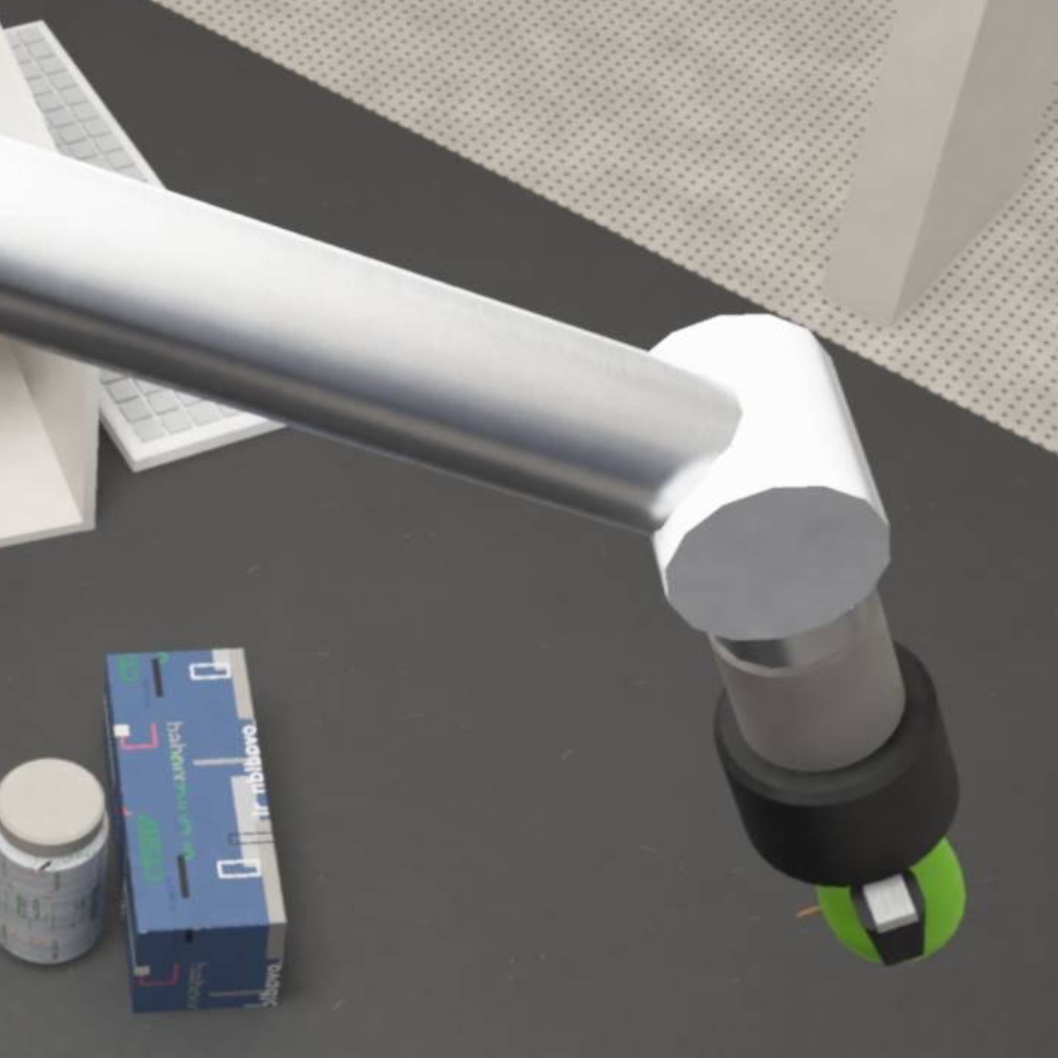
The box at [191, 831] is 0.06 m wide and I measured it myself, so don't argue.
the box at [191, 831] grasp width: 0.06 m
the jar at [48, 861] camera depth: 1.08 m
